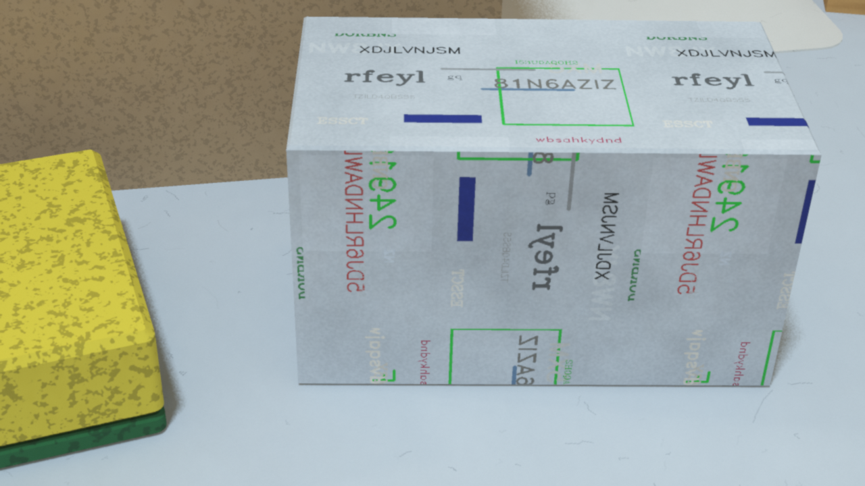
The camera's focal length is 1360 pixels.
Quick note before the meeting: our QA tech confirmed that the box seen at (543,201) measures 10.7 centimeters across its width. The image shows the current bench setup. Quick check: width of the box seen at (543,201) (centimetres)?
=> 10.7
